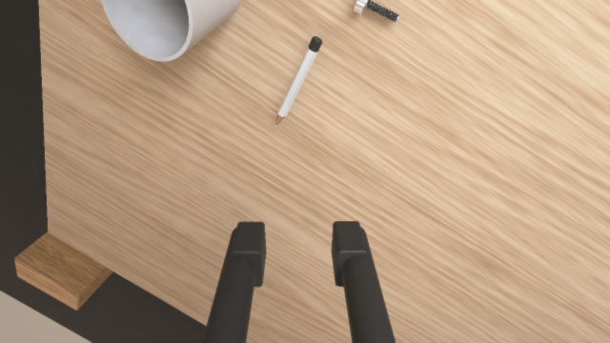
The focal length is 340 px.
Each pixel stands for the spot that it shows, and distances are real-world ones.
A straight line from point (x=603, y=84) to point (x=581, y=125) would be 3.6 cm long.
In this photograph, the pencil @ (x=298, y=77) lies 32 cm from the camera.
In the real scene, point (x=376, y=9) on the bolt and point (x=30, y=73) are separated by 191.7 cm, point to point.
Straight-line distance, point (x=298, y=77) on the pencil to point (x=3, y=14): 179.1 cm.
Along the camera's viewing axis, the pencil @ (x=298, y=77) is 32 cm out.
